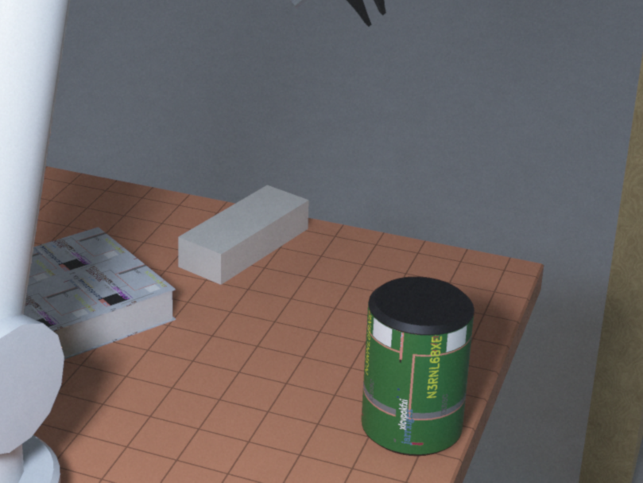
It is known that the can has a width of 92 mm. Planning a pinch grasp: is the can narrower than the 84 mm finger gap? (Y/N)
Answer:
N
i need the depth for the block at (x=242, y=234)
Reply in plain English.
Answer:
1575 mm from the camera.
